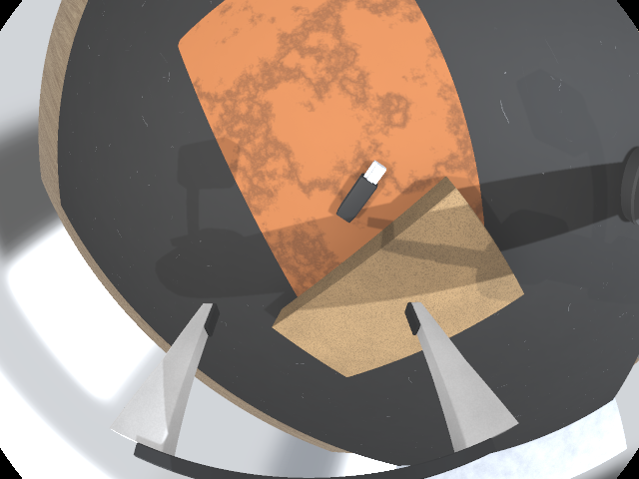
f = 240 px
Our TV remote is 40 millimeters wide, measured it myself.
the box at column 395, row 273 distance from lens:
186 millimeters
